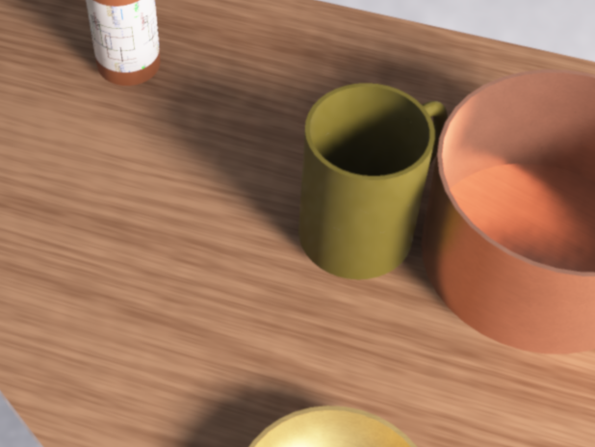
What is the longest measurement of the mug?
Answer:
approx. 13.3 cm
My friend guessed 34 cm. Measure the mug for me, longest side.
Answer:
approx. 13.3 cm
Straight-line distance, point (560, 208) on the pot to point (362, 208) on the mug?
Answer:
approx. 18.1 cm
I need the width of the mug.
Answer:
approx. 8 cm
